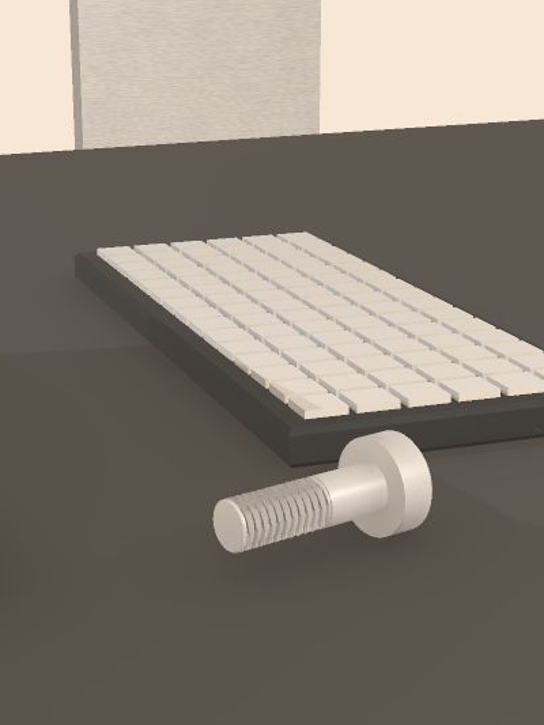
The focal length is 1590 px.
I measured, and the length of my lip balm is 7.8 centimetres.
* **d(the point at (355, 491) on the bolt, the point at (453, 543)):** 3.5 centimetres
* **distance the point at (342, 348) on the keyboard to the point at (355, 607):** 19.9 centimetres
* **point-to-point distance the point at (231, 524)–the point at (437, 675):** 7.9 centimetres
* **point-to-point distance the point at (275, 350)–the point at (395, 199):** 41.6 centimetres
